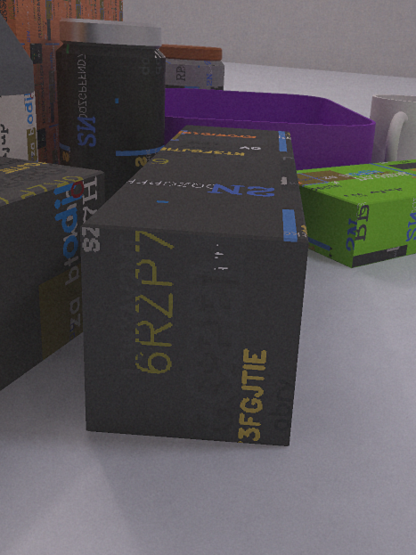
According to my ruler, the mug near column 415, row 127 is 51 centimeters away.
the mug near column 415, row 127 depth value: 51 centimeters
